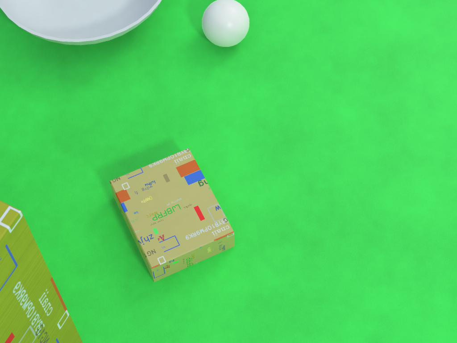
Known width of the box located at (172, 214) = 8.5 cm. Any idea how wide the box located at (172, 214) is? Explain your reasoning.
Actual size = 8.5 cm (from the question)
No estimate is needed, so the answer is 8.5 cm.
